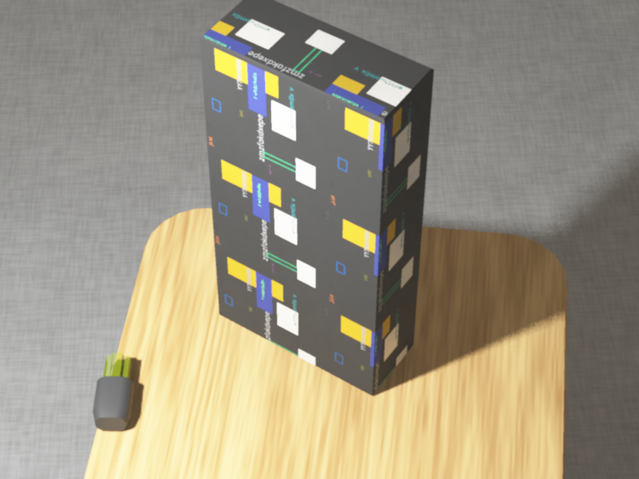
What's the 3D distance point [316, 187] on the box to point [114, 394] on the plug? approx. 5.9 in
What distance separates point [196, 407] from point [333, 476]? approx. 3 in
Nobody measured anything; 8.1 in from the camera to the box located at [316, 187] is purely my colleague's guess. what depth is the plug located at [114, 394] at approx. 28.8 in
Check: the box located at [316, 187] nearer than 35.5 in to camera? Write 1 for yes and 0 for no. 1
